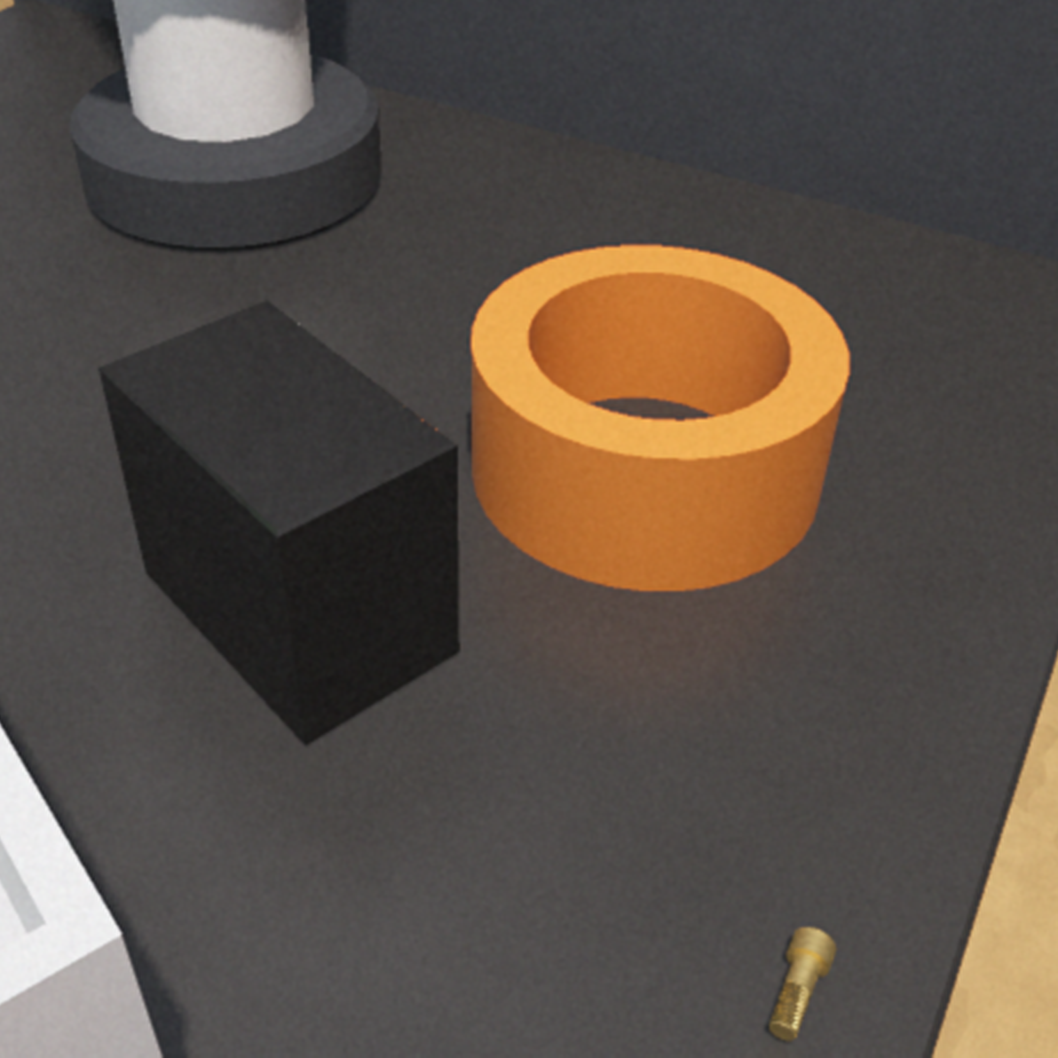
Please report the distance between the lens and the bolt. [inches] 10.7
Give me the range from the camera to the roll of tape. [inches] 13.4
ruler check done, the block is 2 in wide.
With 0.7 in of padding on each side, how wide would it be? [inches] 3.4
